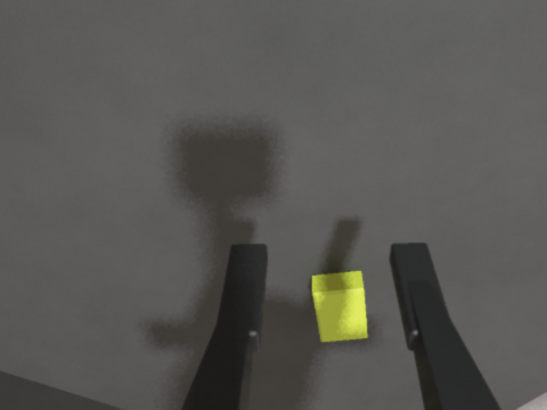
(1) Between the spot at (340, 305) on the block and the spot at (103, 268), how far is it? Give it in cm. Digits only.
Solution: 11.1
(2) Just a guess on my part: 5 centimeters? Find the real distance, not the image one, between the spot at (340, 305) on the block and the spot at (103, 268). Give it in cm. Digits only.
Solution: 11.1
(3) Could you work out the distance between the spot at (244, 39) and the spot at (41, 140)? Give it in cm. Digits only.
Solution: 8.8
